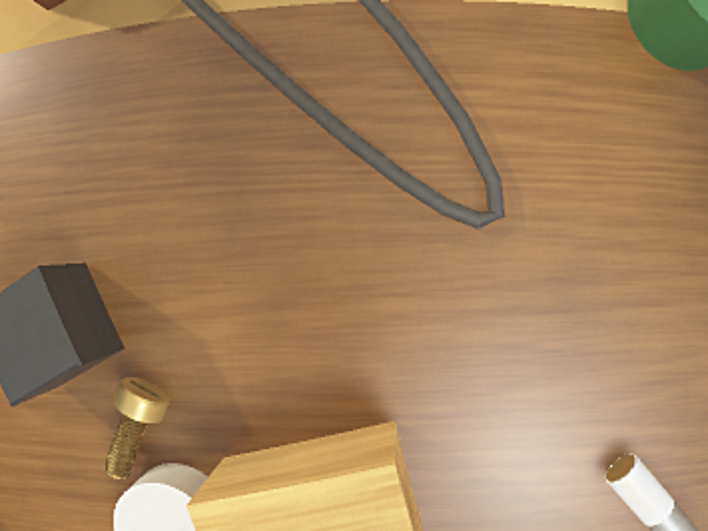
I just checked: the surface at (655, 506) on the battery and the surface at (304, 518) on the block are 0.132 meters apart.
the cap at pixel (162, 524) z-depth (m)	0.196
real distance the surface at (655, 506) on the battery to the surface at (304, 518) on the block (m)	0.132
